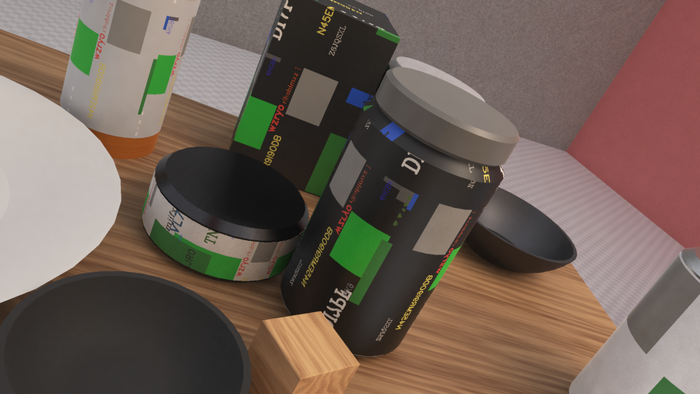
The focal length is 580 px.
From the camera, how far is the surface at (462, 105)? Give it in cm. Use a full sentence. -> The z-distance from the camera to the surface at (462, 105) is 25.4 cm.
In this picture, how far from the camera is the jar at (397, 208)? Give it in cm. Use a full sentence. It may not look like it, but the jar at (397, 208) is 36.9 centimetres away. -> The jar at (397, 208) has a depth from the camera of 36.9 cm.
